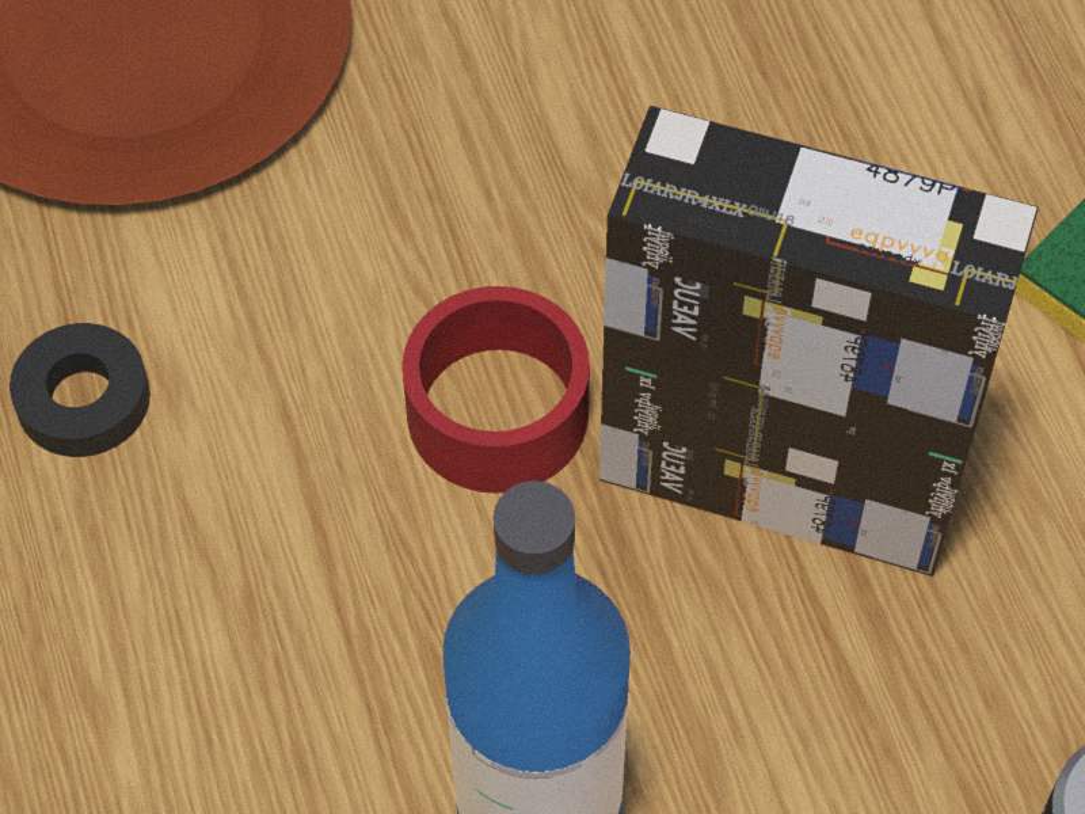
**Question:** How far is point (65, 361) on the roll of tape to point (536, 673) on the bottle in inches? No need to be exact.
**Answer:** 16 in

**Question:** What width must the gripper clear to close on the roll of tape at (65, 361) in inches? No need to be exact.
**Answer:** 3 in

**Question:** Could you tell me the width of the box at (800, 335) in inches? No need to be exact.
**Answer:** 7 in

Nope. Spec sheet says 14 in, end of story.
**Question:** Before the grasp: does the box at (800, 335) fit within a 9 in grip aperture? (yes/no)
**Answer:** no

